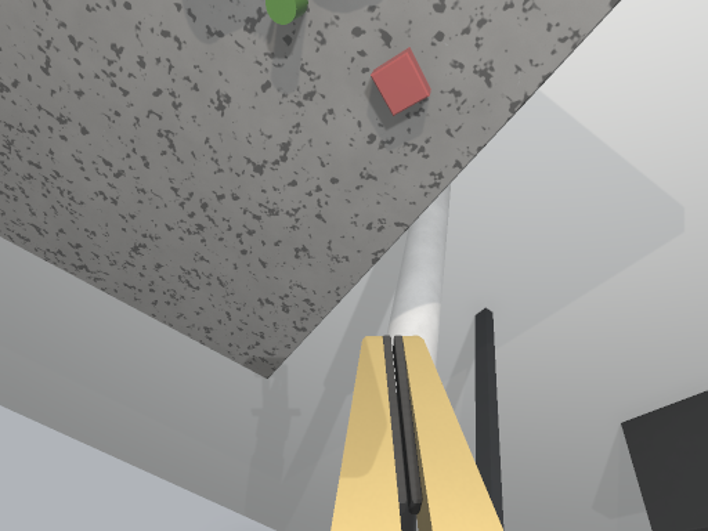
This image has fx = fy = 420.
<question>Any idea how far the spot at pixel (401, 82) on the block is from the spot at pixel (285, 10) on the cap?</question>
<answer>10.4 cm</answer>
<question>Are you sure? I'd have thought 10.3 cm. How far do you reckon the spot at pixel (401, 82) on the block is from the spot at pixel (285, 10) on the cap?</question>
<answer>10.4 cm</answer>
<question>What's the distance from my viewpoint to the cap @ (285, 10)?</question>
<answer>31.7 cm</answer>
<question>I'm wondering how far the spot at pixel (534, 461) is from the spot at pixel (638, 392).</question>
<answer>78 cm</answer>
